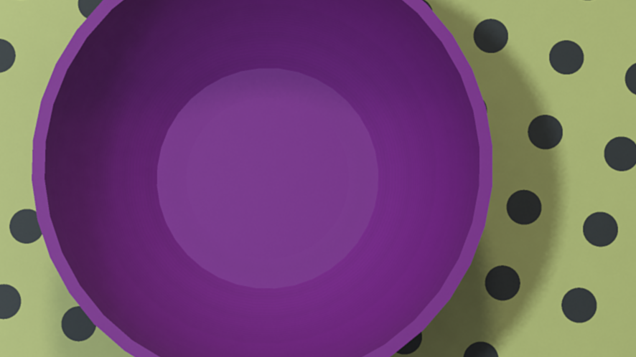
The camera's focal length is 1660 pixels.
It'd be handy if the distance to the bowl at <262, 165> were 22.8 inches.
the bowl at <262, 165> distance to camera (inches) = 16.4
